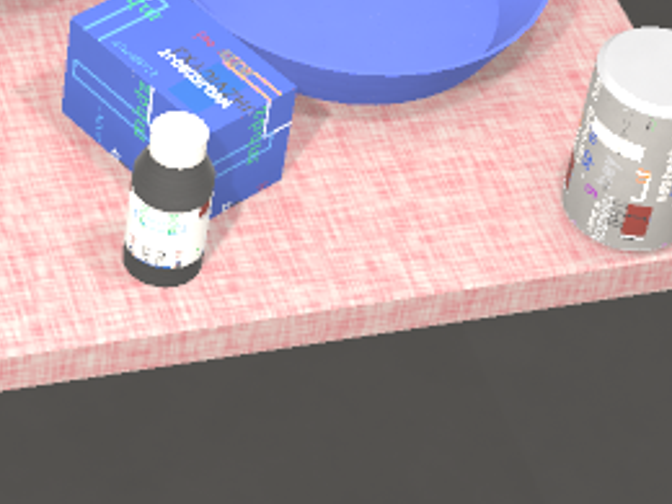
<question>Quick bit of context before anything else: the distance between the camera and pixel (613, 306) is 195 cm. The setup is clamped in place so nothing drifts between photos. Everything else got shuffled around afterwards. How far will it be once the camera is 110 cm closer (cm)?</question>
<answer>85 cm</answer>
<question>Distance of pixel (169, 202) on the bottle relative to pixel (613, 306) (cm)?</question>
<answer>79 cm</answer>
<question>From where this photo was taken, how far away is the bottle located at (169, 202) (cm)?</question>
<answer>120 cm</answer>
